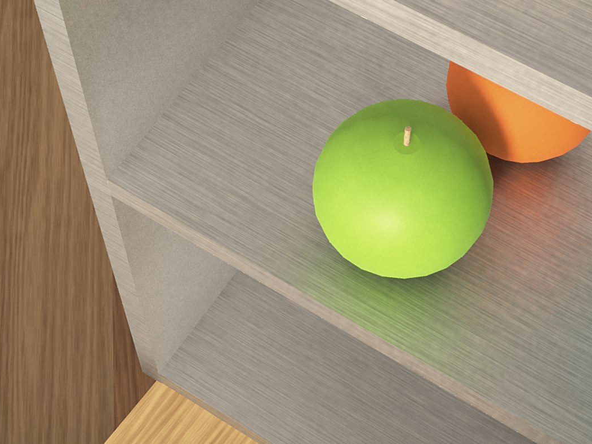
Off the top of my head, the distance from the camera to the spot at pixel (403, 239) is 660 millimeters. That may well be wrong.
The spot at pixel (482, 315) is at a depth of 566 millimeters.
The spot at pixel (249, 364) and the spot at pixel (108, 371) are 1010 millimeters apart.
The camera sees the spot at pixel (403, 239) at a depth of 527 millimeters.
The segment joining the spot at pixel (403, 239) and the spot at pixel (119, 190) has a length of 146 millimeters.
